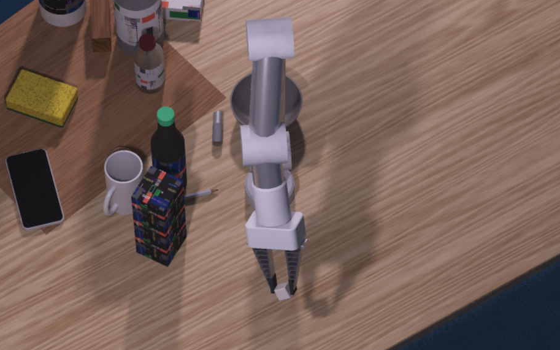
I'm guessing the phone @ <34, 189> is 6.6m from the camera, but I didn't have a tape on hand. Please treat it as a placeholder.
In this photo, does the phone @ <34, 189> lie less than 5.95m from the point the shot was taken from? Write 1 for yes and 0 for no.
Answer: 1
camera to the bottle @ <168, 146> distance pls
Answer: around 5m
